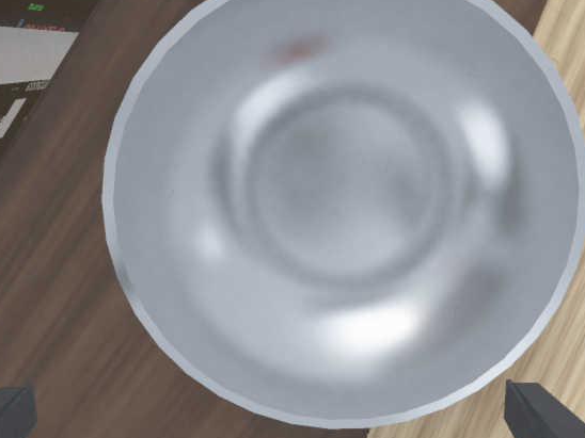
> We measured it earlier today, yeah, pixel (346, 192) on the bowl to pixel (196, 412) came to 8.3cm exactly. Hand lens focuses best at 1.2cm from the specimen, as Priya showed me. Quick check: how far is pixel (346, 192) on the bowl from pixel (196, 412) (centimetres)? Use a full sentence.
From pixel (346, 192) on the bowl to pixel (196, 412) it is 8.3 cm.
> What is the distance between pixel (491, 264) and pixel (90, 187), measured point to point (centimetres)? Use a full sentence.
In the real scene, pixel (491, 264) and pixel (90, 187) are separated by 11.1 cm, point to point.
